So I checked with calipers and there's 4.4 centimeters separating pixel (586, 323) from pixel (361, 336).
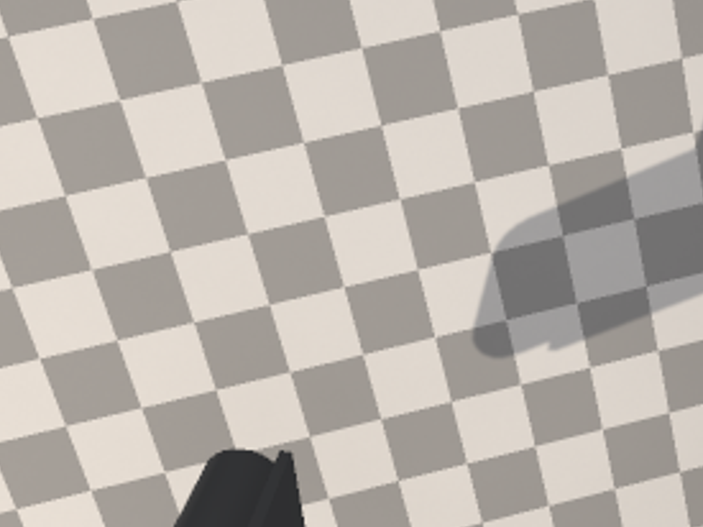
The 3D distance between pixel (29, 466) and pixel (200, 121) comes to 7.5 centimeters.
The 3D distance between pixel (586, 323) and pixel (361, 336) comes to 4.4 centimeters.
